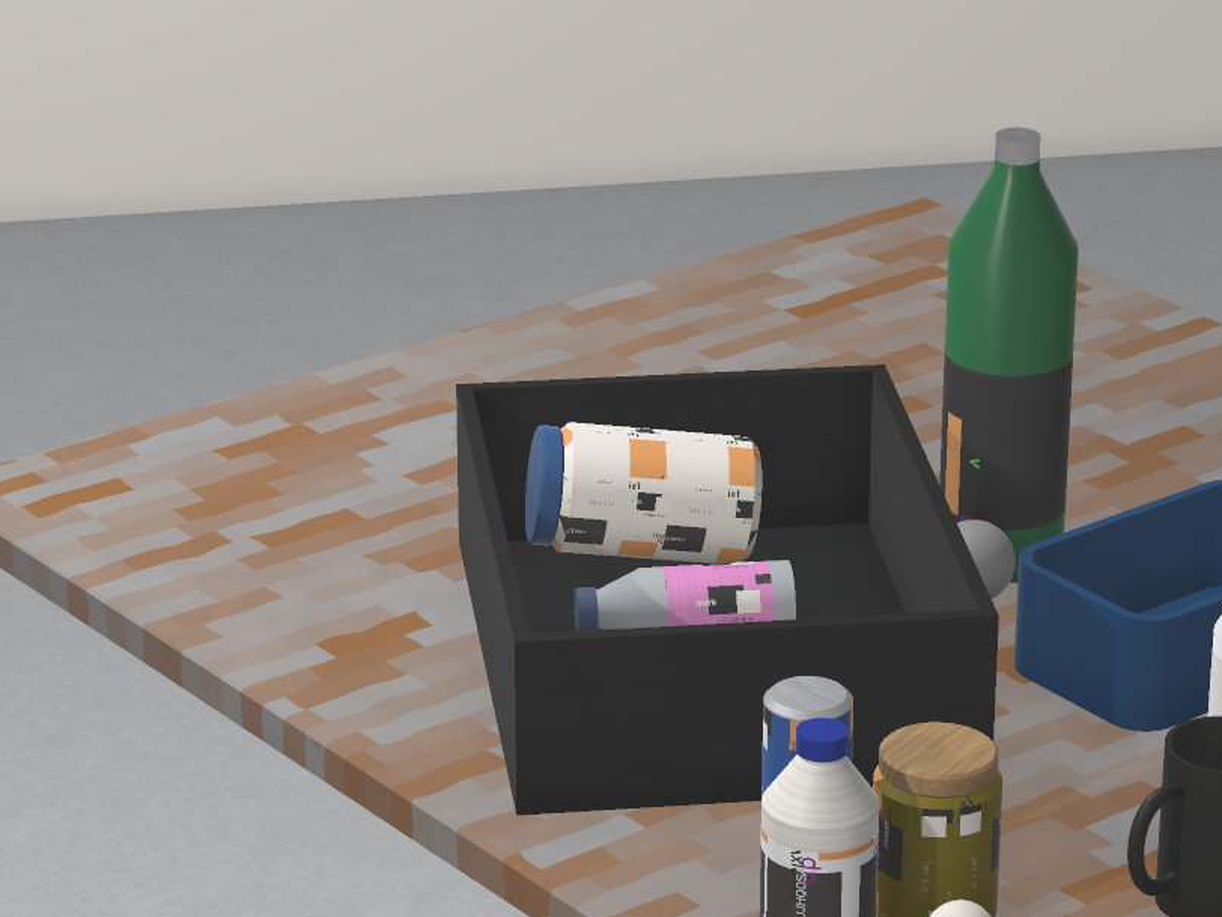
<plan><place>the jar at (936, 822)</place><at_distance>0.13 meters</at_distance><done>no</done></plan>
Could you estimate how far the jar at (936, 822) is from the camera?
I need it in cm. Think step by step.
Actual size ~ 10.8 cm
Opposite edges: (937, 723), (937, 907)
Size in pixels = 907 - 723 = 184 px
Focal length ~ 4350 px
Depth = focal length * actual size / size in pixels = 4350 * 10.8 / 184 = 255.3 cm
